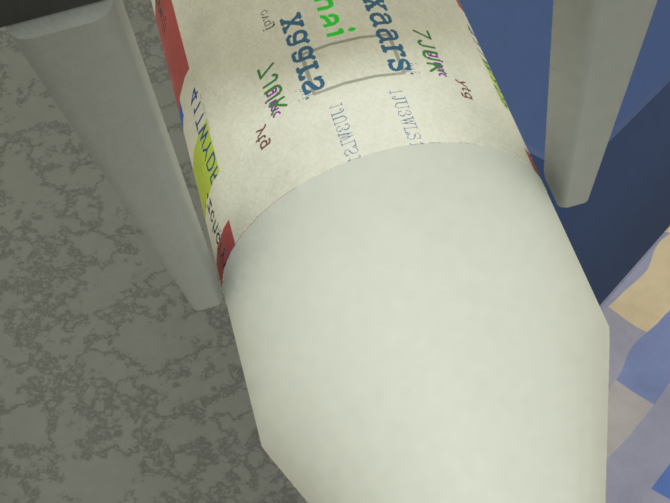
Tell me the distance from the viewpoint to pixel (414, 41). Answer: ~250 millimetres
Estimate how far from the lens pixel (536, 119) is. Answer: ~1111 millimetres
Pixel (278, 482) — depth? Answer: ~1587 millimetres
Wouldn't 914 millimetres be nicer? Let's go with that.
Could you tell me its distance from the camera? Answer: ~1587 millimetres
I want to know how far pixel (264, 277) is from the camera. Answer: ~231 millimetres
